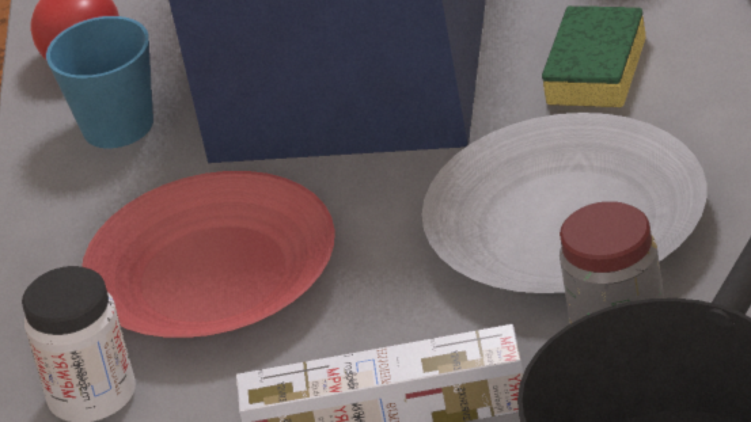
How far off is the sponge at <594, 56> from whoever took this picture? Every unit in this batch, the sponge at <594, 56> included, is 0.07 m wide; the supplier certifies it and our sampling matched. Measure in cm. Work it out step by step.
True size = 7.0 cm (given)
Edge pixels: (549, 55), (639, 57)
Size in the image = √((639 - 549)² + (57 - 55)²) = 90 px
Focal length ≈ 2920 px
Depth = focal length · true size / size in the image = 2920 · 7.0 / 90 = 227.1 cm
